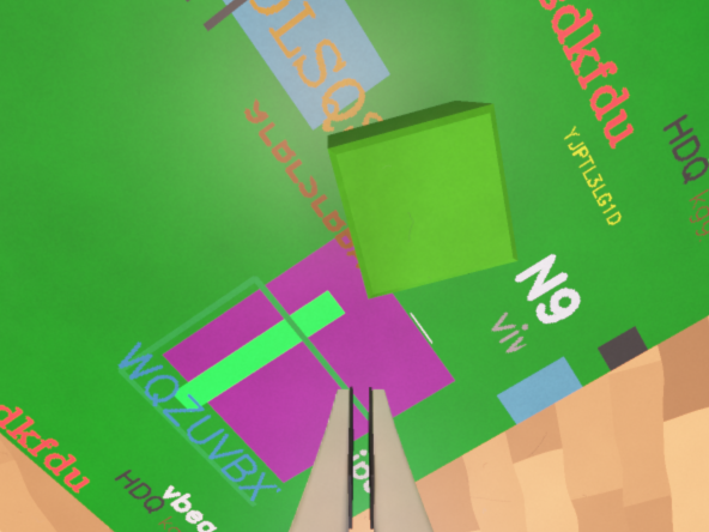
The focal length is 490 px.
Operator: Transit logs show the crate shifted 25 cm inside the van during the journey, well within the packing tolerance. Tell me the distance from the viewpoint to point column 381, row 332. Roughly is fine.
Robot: I'd estimate 13 cm.
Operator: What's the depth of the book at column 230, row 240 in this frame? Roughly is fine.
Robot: Depth: 12 cm.
